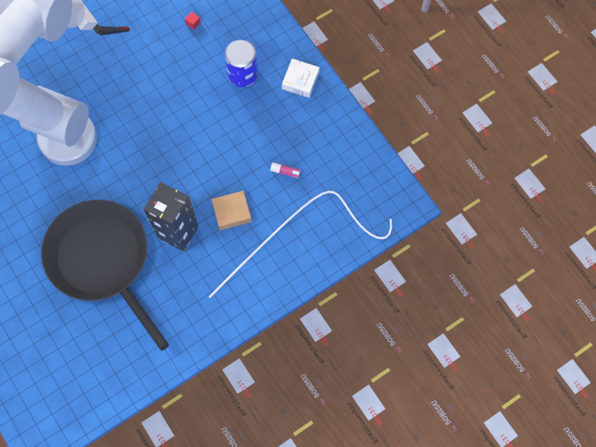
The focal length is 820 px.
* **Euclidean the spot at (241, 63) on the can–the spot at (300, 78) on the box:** 0.16 m.
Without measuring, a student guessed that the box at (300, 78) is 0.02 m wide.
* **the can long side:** 0.12 m.
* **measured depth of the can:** 1.94 m.
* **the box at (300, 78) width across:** 0.08 m.
